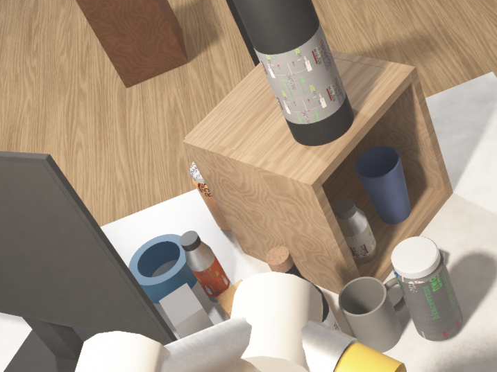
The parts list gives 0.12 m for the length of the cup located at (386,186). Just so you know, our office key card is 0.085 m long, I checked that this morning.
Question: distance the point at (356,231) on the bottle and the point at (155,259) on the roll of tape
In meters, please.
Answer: Roughly 0.375 m

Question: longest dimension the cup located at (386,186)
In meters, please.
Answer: 0.12 m

